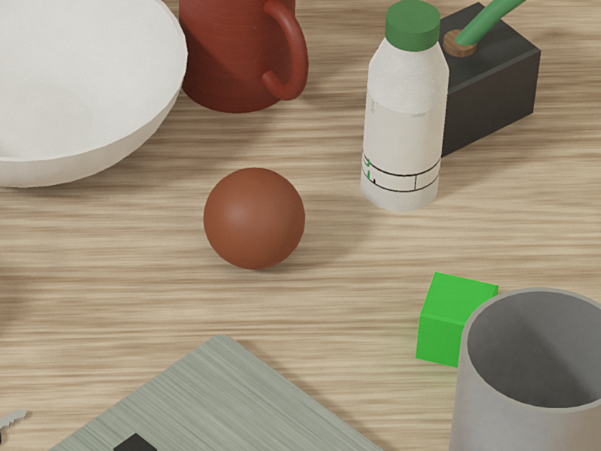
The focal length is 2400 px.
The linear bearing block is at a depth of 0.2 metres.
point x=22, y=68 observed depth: 1.5 metres.
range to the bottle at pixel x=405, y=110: 1.3 metres.
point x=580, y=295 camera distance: 1.2 metres.
